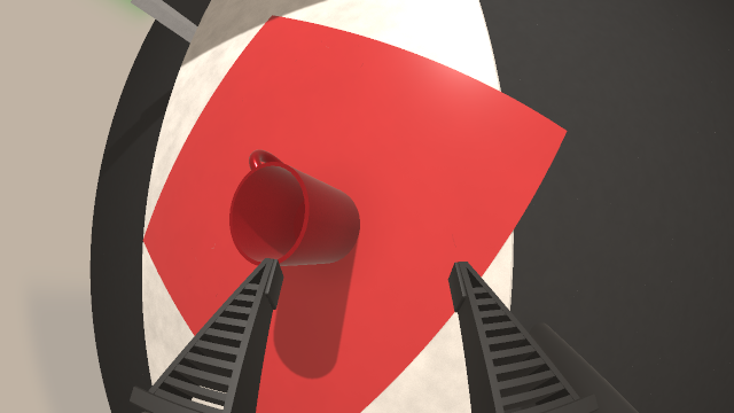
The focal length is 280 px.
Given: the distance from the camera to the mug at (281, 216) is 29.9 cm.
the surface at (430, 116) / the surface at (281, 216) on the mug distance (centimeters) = 19.9
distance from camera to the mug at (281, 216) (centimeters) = 29.9
